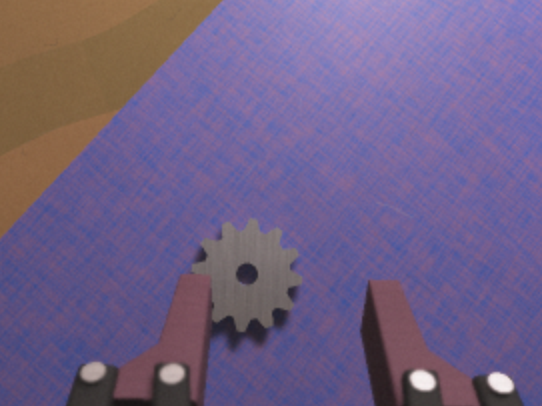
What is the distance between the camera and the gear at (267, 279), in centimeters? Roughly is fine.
24
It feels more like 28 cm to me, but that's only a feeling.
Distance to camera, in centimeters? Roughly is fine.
24
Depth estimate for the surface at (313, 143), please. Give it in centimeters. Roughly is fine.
26
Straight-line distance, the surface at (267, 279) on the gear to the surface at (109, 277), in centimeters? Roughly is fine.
6
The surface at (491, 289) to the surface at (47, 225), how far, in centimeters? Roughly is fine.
19
